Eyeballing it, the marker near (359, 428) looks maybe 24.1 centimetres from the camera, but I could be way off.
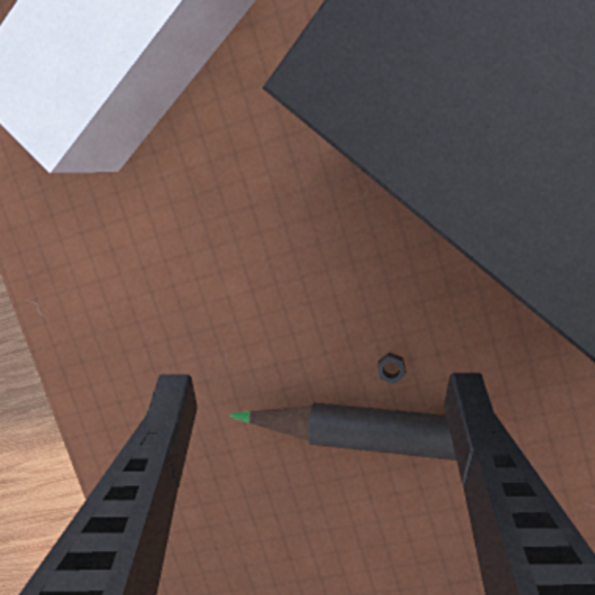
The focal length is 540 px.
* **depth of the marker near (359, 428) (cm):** 19.9
